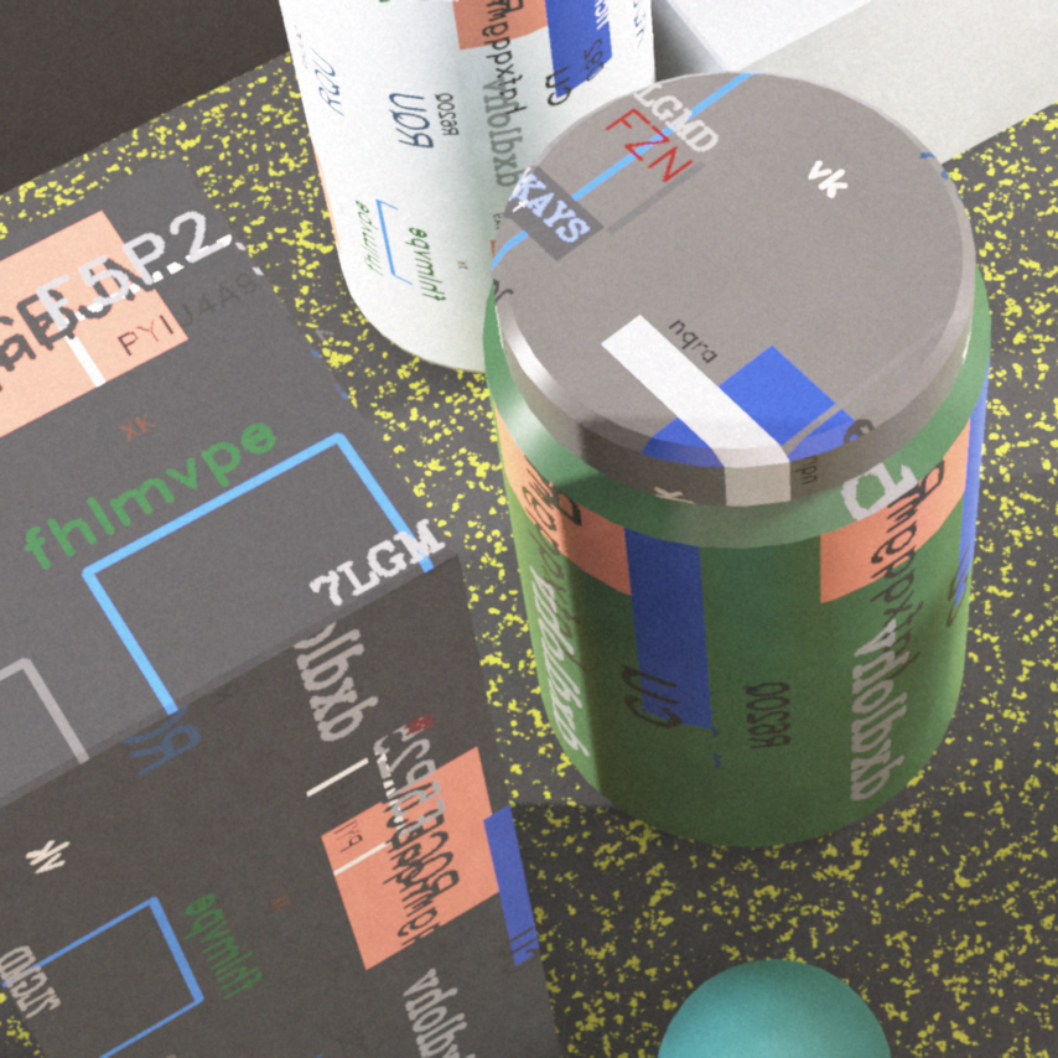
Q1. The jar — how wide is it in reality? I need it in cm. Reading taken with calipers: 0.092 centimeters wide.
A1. 0.092 centimeters can't be right. It looks like about 7.8 centimeters.

